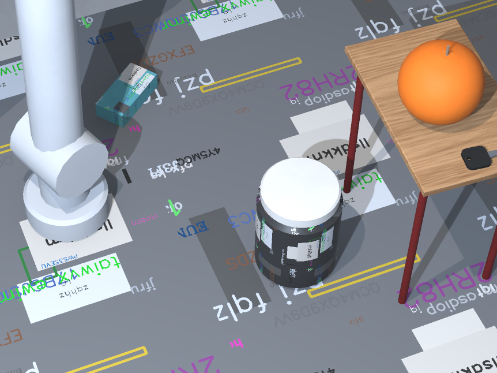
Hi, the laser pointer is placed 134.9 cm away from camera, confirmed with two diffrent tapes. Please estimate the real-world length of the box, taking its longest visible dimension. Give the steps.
Depth ≈ 145.8 cm
Opposite edges: (105, 119), (147, 70)
Span in the image = √((147 − 105)² + (119 − 70)²) = 65 px
Focal length ≈ 1300 px
Real span = depth × span in the image ÷ focal length = 145.8 × 65 ÷ 1300 = 7.3 cm
